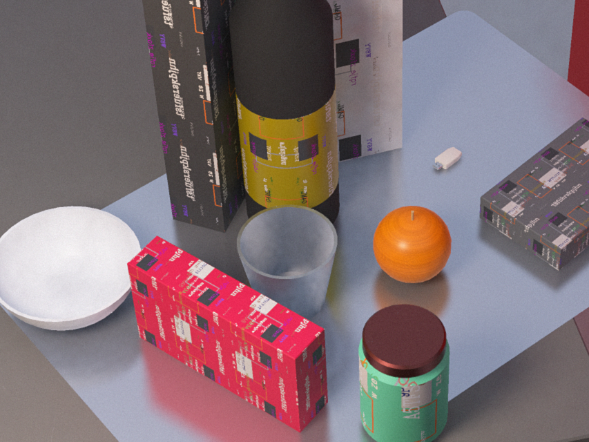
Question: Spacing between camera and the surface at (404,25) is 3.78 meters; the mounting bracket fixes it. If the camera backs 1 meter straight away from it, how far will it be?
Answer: 4.78 meters

